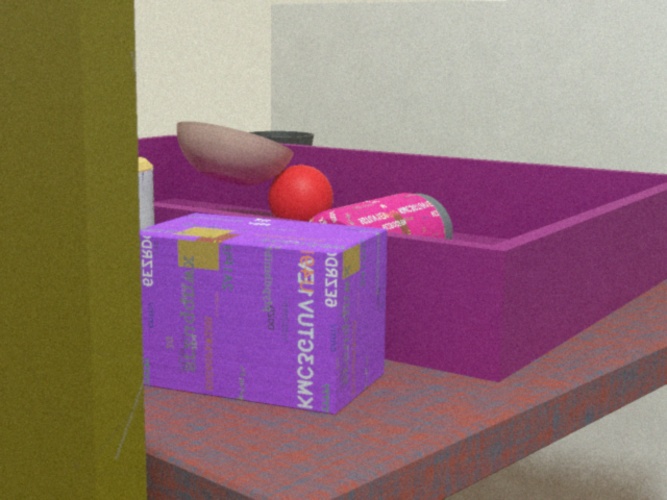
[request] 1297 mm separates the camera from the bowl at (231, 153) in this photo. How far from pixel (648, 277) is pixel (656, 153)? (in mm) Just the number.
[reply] 707
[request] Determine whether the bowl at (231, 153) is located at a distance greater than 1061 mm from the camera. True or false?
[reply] True
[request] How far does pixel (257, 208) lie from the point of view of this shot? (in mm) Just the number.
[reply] 1549
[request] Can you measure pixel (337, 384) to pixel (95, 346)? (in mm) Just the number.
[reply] 297
